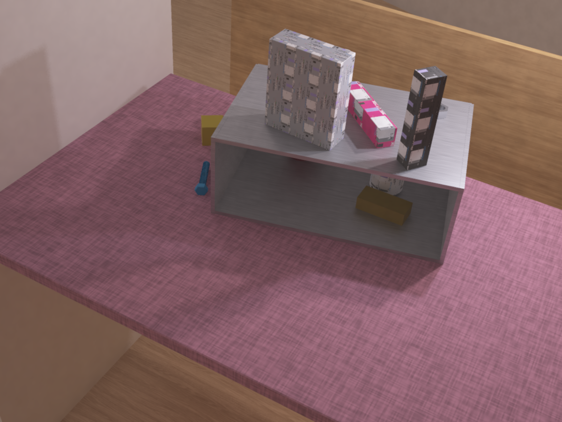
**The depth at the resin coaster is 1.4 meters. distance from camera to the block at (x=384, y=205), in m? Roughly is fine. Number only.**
1.5

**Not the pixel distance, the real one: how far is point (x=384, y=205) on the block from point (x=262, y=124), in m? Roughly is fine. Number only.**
0.3

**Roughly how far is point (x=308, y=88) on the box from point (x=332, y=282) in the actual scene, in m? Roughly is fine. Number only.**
0.4

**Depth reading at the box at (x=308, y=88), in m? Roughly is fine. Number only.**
1.4

